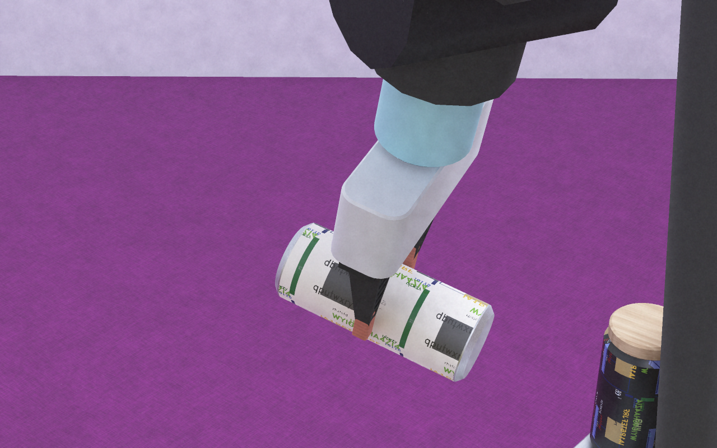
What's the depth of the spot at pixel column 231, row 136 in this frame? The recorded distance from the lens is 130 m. Roughly 130.3 inches. The 130 m figure must have the wrong number or unit.
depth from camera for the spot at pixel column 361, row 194 I'd say 26.6 inches.
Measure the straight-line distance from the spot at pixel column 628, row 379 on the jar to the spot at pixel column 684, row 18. Approximately 30.5 inches.
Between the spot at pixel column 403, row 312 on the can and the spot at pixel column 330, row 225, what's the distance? About 85 inches, straight-line.
